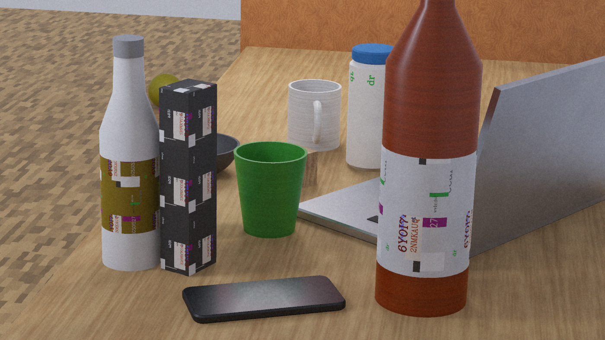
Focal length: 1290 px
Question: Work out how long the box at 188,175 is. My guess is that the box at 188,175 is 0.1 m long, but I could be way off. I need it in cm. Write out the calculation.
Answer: Depth ≈ 126.1 cm
Opposite edges: (188, 78), (188, 276)
Apparent size = 276 - 78 = 198 px
Real size = depth × apparent size / focal length = 126.1 × 198 / 1290 = 19.4 cm
